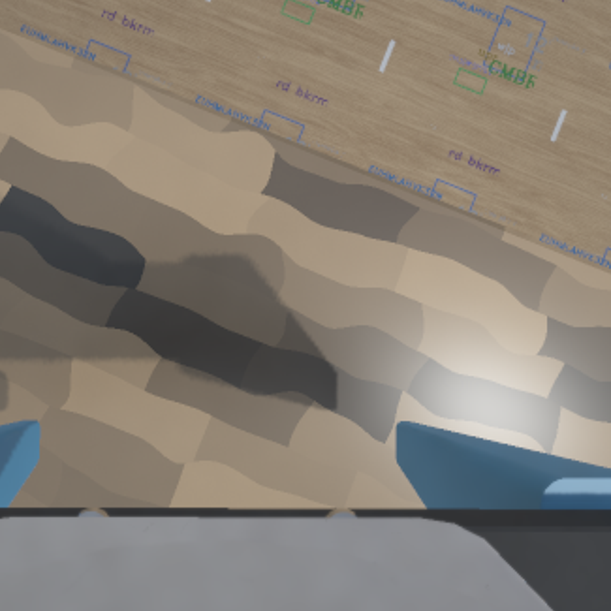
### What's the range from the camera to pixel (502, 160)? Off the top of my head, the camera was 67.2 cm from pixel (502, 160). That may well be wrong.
91.2 cm.

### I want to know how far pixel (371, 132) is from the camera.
86.9 cm.

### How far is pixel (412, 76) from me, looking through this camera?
87.2 cm.

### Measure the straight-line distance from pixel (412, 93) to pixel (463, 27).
13.5 cm.

